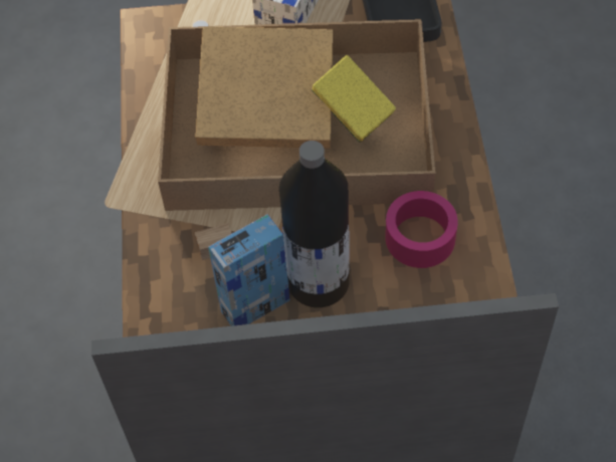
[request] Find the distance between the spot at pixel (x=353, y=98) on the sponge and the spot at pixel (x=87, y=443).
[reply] 0.98 meters.
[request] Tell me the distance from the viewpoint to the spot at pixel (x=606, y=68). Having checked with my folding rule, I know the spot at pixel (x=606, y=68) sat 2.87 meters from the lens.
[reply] 2.87 meters.
